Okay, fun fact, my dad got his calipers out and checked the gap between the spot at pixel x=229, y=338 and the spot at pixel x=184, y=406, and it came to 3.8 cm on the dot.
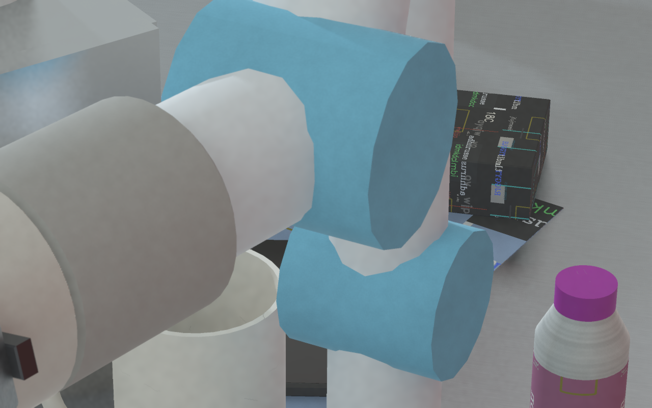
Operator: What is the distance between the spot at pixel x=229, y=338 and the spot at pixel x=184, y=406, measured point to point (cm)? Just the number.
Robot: 3.8
